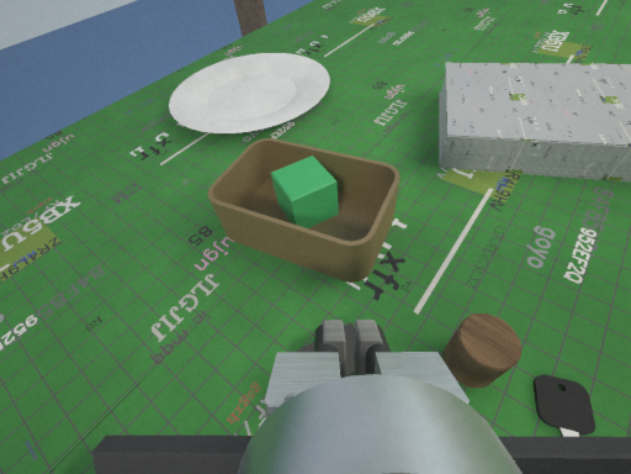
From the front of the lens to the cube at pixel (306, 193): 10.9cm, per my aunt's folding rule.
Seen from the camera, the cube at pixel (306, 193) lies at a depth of 10.9cm.
